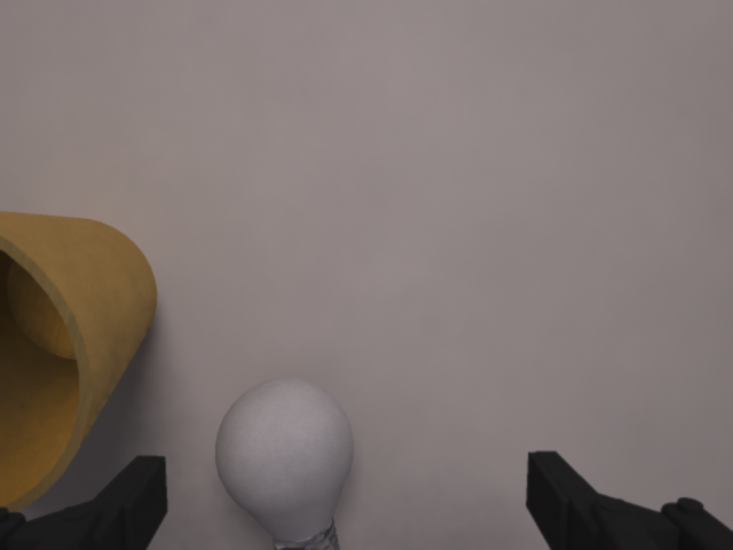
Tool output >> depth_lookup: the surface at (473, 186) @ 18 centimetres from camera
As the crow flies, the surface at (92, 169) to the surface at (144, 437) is 8.7 centimetres.
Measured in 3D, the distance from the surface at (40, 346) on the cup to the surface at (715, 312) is 21.3 centimetres.
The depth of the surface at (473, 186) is 18 centimetres.
